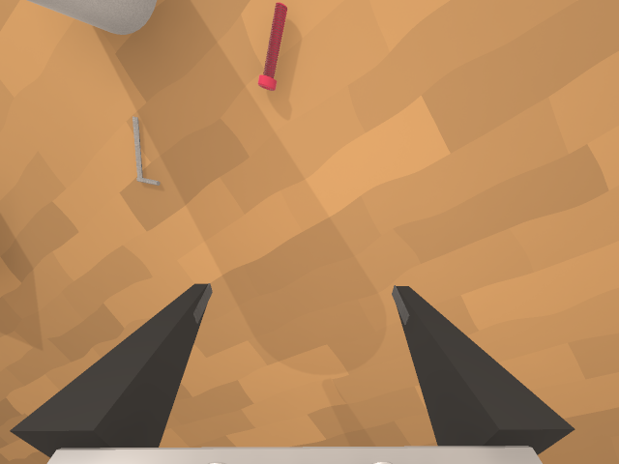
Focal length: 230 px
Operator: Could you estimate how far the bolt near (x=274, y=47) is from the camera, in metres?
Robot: Estimated at 0.113 metres.
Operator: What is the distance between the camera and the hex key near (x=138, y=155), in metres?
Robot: 0.148 metres, roughly.
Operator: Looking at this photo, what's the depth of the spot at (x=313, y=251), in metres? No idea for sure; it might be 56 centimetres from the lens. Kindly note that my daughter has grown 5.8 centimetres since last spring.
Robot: The camera is 0.15 metres from the spot at (x=313, y=251).
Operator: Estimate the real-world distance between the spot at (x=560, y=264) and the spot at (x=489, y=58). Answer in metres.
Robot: It's about 0.114 metres.
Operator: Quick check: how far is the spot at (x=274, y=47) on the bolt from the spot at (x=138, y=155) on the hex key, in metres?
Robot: That's roughly 0.107 metres.
